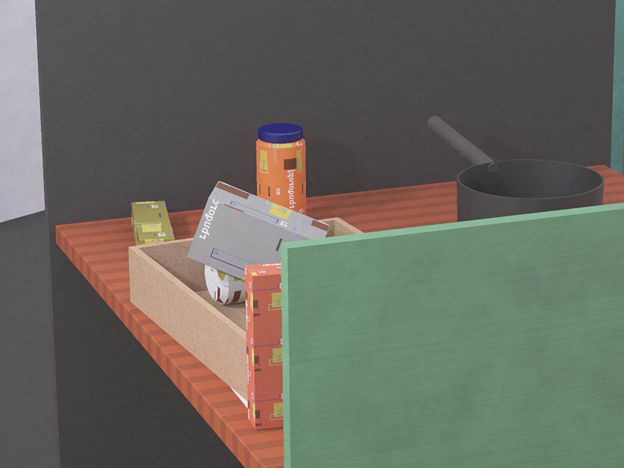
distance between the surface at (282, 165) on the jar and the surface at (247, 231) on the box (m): 0.4
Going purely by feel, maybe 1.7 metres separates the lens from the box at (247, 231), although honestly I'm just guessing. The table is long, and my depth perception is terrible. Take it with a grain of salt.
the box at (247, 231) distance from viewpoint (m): 2.7
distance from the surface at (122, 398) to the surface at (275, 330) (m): 0.9
